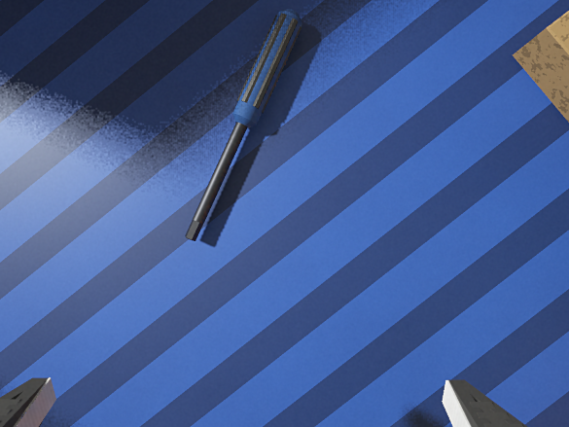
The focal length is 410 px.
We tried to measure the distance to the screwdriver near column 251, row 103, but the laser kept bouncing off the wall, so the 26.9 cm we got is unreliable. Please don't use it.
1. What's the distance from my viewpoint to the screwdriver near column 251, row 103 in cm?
20.2 cm
